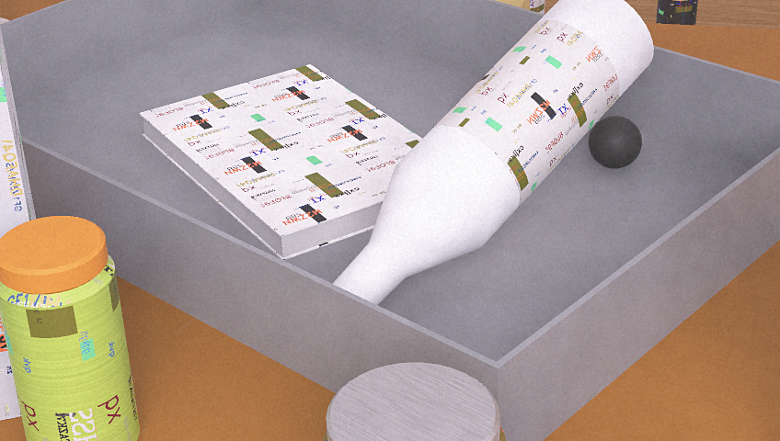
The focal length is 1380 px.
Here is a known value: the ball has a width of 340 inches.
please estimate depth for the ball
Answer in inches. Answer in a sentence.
I'd estimate 39.9 inches.
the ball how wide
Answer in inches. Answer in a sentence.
I think there's been a mix-up: it looks like 1.5 inches, not 340 inches.
